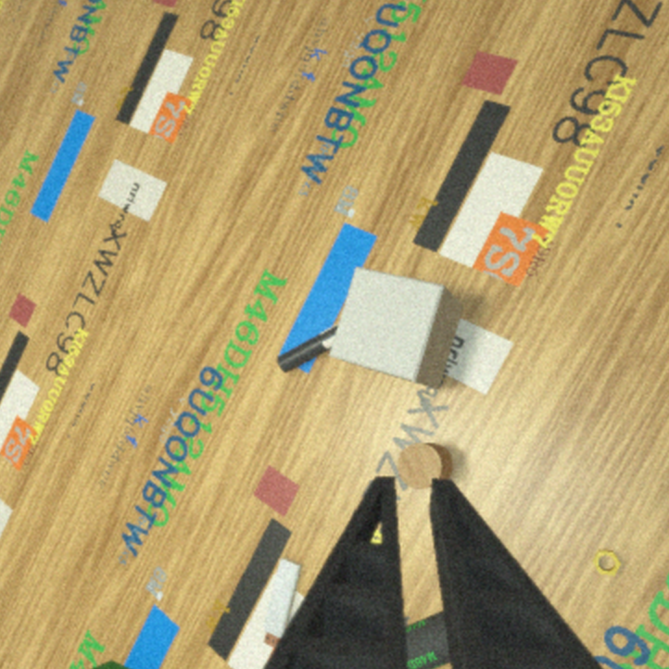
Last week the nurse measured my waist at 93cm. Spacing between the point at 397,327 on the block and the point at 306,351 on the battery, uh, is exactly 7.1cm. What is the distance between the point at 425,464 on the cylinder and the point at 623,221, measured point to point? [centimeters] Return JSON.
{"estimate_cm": 14.4}
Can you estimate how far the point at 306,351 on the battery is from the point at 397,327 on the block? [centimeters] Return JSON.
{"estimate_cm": 7.1}
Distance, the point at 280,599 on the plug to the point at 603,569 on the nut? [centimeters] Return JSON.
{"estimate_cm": 15.9}
